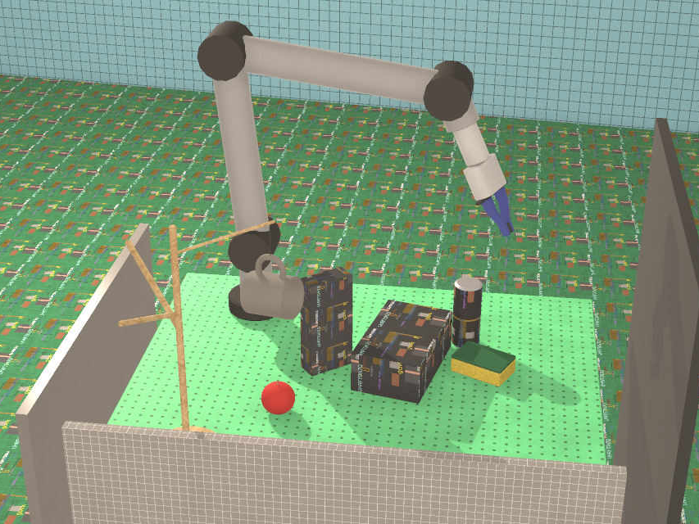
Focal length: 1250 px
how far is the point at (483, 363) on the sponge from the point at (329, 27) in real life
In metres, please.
about 3.23 m
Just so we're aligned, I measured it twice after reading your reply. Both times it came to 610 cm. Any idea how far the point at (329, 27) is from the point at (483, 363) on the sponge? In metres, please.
6.1 m
